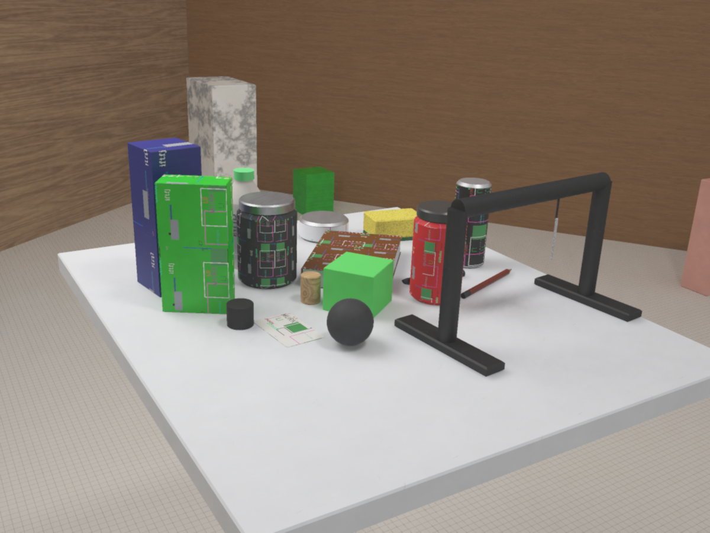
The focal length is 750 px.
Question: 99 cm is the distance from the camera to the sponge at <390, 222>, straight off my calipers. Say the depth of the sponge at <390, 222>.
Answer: 99 cm

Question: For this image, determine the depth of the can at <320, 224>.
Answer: 97 cm

